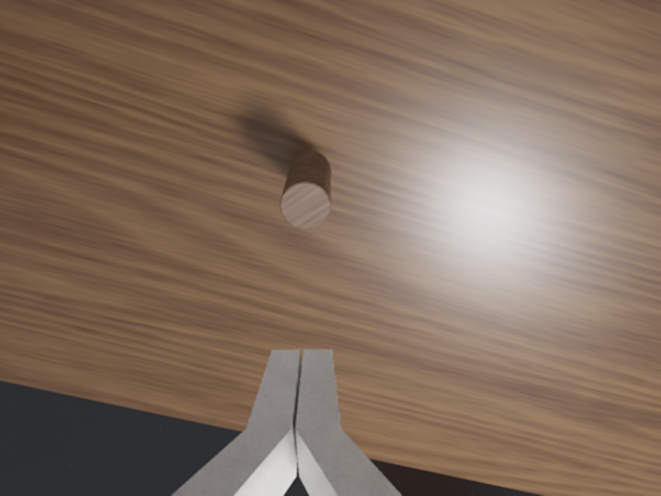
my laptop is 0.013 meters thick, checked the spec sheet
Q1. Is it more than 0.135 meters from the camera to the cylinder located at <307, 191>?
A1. yep

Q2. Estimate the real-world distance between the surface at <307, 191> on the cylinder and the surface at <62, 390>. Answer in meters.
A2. 0.266 meters

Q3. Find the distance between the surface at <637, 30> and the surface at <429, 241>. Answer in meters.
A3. 0.149 meters

